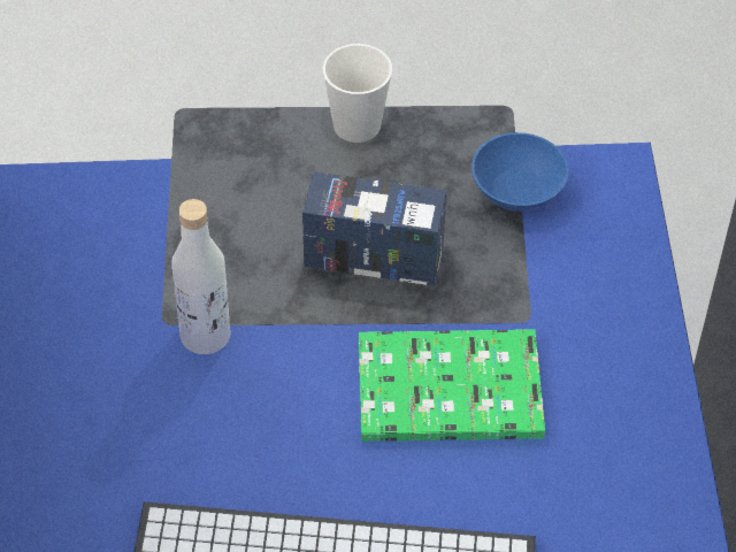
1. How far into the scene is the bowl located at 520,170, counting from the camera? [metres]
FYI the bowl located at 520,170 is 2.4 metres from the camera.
2.4 m
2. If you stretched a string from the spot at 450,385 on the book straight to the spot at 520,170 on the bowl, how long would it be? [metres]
0.35 m
